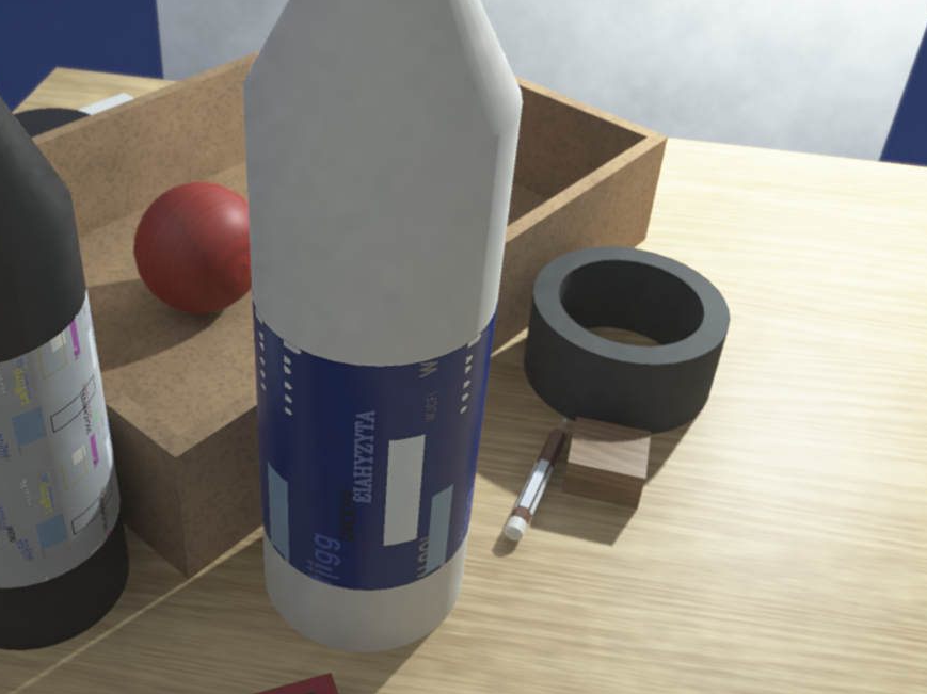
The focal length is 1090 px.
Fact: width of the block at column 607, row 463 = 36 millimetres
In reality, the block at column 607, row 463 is 36 millimetres wide.
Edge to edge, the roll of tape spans 96 millimetres.
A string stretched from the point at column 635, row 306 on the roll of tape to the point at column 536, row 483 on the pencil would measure 146 millimetres.
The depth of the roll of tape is 610 millimetres.
